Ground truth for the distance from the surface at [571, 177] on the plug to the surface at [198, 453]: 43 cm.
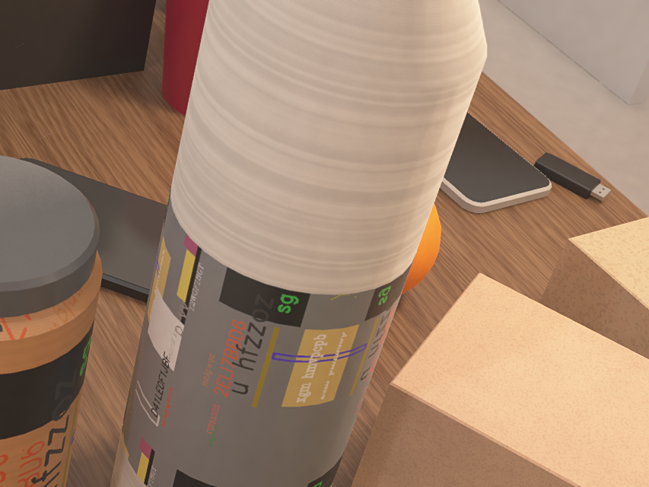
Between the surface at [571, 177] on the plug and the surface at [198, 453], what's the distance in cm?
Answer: 43 cm
